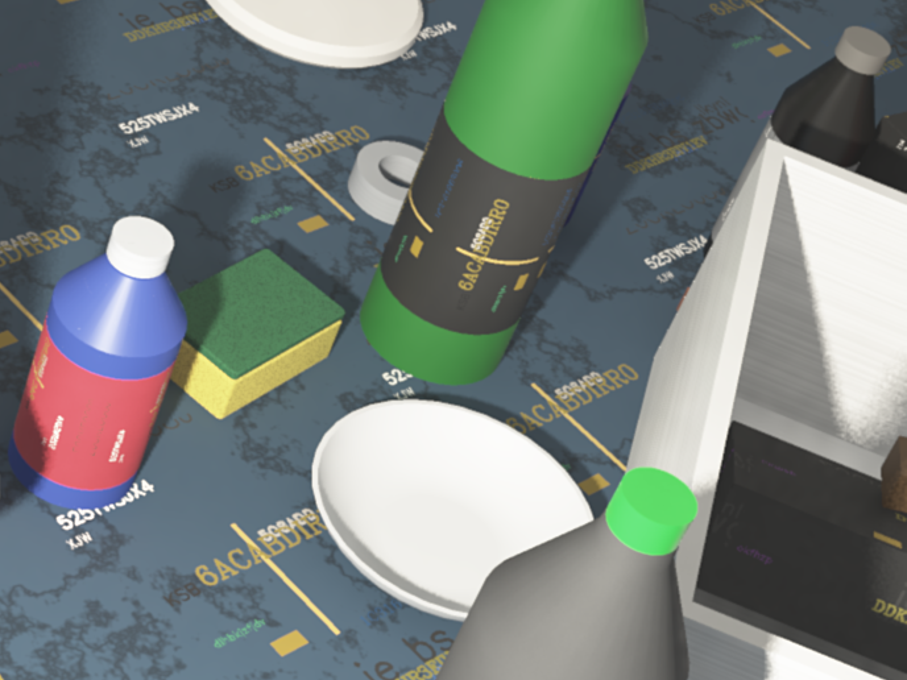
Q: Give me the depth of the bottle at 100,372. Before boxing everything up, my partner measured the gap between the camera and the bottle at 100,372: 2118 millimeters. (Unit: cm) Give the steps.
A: Distance: about 211.8 cm, as given
Answer: 211.8 cm
